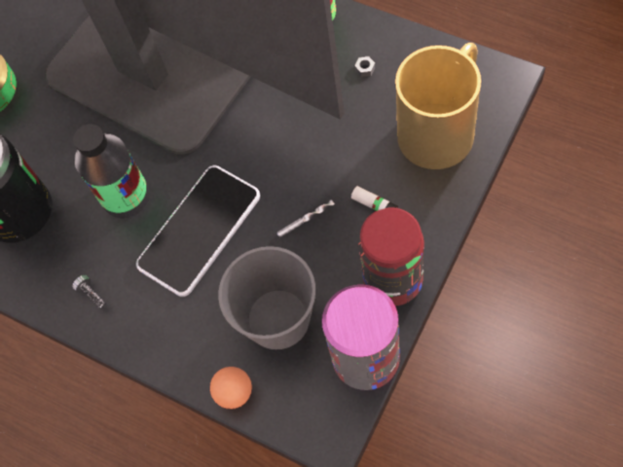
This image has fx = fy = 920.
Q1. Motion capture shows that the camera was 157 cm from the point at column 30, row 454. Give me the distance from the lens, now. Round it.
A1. 157 cm

